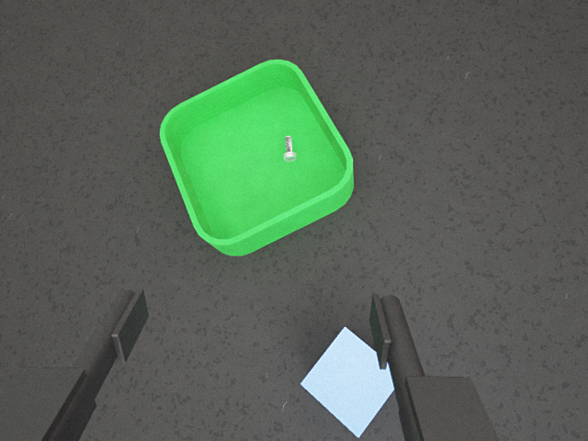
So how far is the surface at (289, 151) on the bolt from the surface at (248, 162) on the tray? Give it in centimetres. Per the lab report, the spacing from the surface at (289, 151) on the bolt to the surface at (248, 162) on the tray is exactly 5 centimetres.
5 centimetres.
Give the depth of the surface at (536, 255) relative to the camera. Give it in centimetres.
36.9 centimetres.
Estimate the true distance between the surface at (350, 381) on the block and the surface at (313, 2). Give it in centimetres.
45.4 centimetres.
